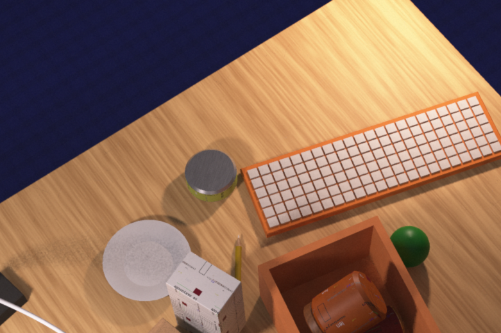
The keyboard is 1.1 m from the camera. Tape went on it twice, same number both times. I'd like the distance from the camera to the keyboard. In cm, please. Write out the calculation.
Depth ~ 110.0 cm (from the question)
There's nothing to calculate: the depth is 110.0 cm.
